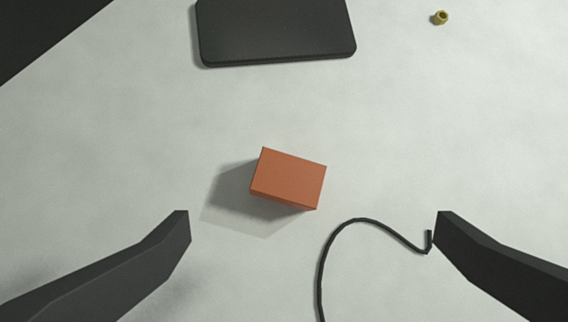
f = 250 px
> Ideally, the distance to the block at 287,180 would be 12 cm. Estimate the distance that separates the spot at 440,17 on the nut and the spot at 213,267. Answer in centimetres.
32.8
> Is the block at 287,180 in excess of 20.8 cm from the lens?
No.
